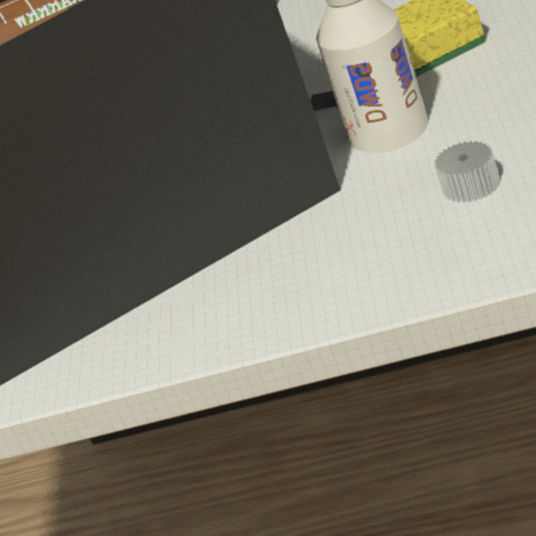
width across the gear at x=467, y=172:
3.8 centimetres
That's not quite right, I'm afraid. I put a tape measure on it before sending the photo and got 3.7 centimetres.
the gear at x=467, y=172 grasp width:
3.7 centimetres
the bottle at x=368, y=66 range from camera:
95.8 centimetres
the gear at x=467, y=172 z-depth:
89.9 centimetres
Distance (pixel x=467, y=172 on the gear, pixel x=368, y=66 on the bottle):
10.9 centimetres
